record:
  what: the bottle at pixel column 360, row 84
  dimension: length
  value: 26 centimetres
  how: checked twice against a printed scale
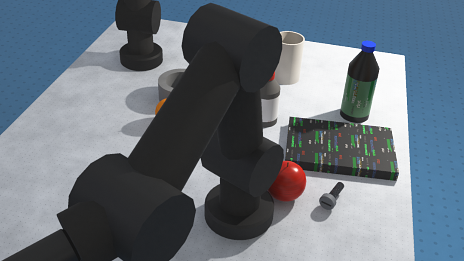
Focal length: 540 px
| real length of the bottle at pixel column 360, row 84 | 26 centimetres |
